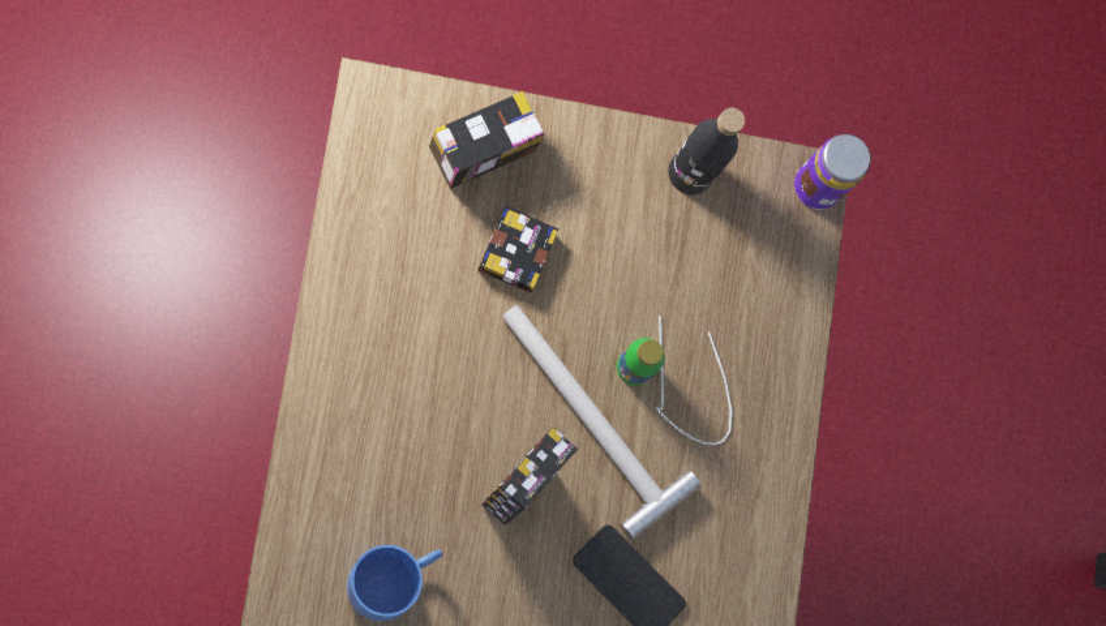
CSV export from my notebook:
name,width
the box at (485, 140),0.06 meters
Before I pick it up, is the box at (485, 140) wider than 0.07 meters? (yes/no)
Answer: No.
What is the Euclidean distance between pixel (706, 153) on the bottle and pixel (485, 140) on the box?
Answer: Straight line: 0.22 meters.
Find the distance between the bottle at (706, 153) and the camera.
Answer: It's 2.08 meters away.
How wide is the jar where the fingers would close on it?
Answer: 0.05 meters wide.
